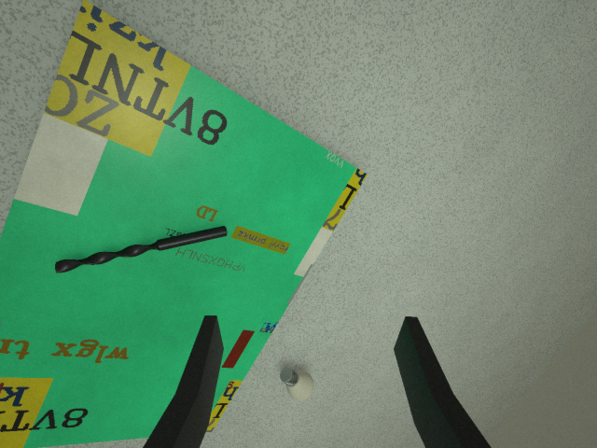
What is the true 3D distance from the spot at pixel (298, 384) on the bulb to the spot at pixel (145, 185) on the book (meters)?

0.203 m

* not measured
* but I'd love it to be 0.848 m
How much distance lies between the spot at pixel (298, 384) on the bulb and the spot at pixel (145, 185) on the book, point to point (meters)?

0.203 m

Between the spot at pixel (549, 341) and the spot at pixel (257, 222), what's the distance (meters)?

0.676 m

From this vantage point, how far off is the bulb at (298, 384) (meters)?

0.26 m

